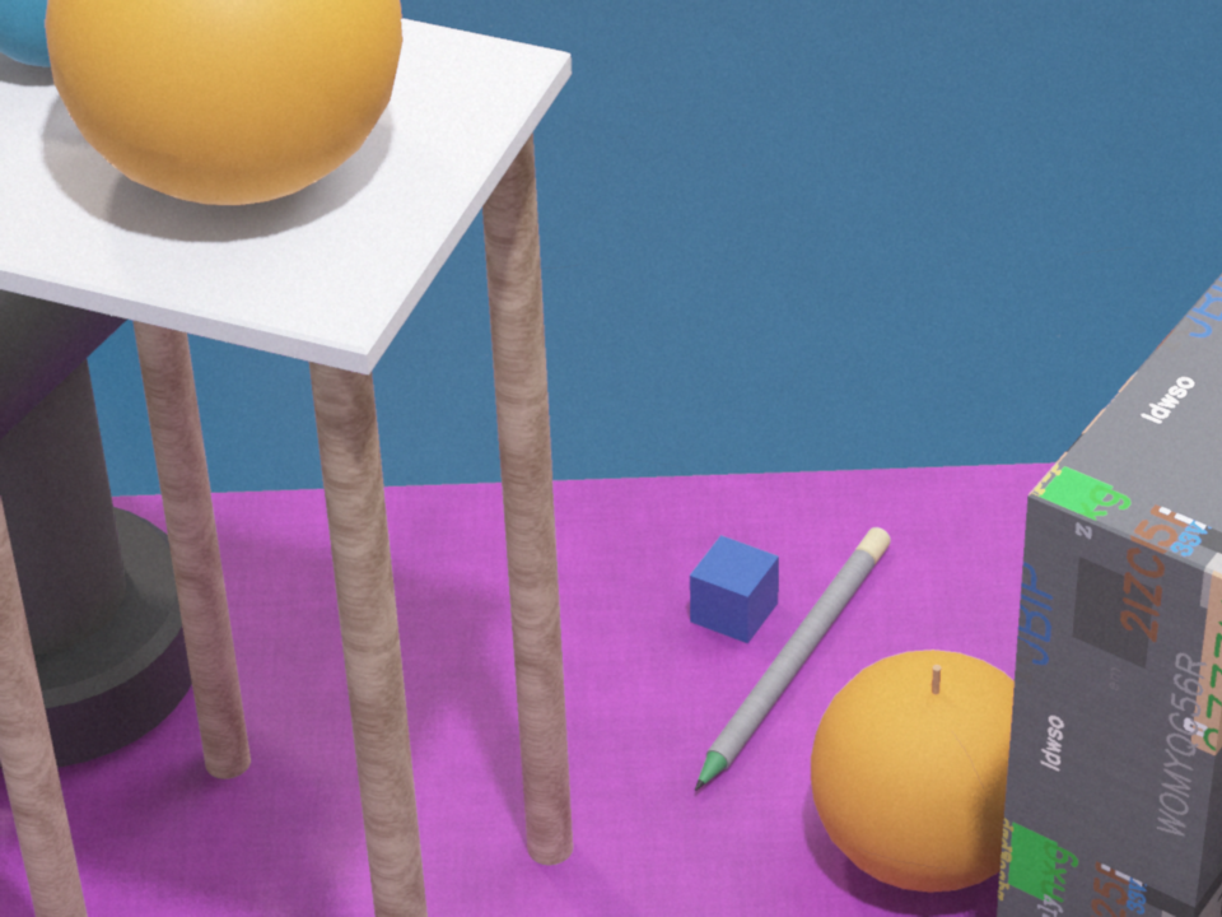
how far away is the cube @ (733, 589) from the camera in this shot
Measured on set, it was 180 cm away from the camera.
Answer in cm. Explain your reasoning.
Depth = 180.0 cm (as stated)
There's nothing to calculate: the depth is 180.0 cm.
